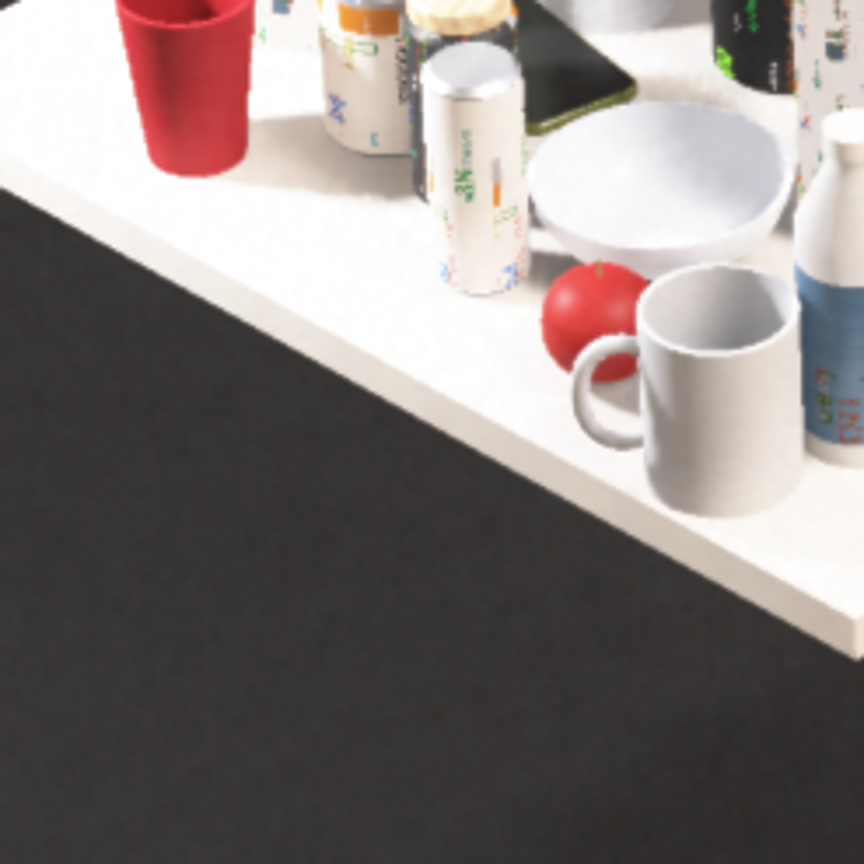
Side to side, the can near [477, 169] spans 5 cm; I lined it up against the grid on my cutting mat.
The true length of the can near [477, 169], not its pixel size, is 13 cm.
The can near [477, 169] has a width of 5 cm.
